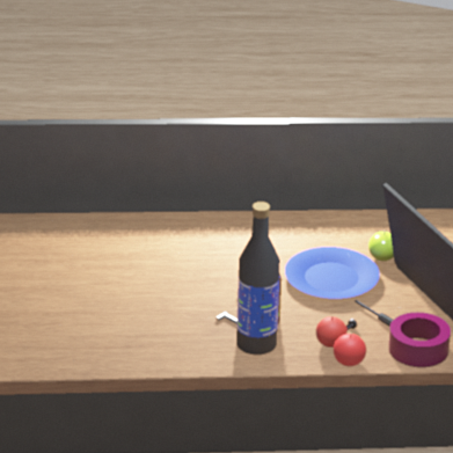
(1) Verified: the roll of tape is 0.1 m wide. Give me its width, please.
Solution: 0.1 m
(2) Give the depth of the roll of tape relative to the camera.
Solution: approximately 3.34 m
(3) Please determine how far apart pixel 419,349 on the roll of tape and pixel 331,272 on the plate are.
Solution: approximately 0.32 m
